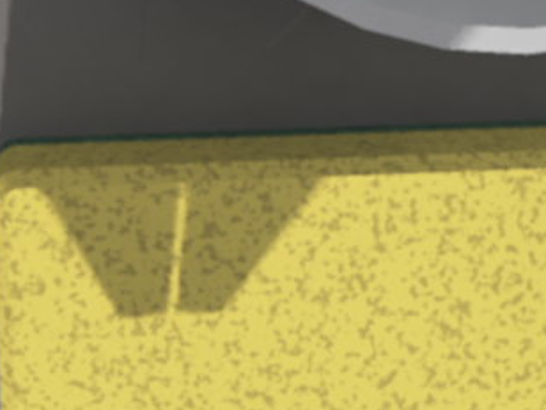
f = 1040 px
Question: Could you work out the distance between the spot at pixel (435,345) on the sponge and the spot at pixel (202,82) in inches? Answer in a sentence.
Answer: The segment joining the spot at pixel (435,345) on the sponge and the spot at pixel (202,82) has a length of 2 inches.

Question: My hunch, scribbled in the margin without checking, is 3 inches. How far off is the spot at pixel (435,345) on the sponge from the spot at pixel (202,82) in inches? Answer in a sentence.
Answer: Taking depth into account, the spot at pixel (435,345) on the sponge and the spot at pixel (202,82) are 2 inches apart.

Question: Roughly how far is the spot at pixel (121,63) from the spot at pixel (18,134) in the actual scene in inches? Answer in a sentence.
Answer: The vector from the spot at pixel (121,63) to the spot at pixel (18,134) has a length of 0.7 inches.

